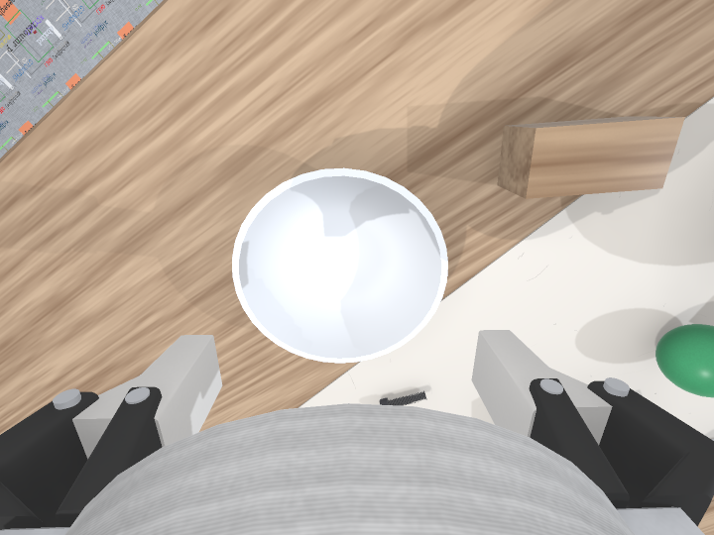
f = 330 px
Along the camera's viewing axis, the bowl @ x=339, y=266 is 17.4 cm out.
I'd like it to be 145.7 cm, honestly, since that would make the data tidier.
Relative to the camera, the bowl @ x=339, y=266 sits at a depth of 17.4 cm.
